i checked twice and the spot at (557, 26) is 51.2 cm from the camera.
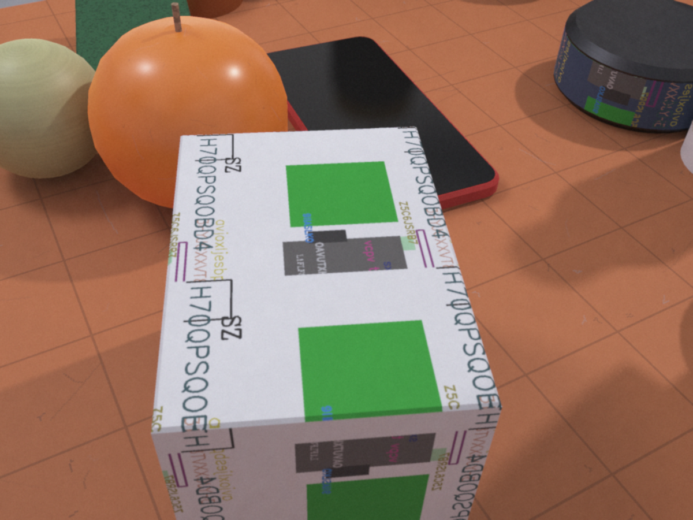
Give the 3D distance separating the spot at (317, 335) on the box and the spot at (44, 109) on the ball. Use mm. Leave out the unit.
213
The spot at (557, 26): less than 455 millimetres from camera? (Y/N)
N
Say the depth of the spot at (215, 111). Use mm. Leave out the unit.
303
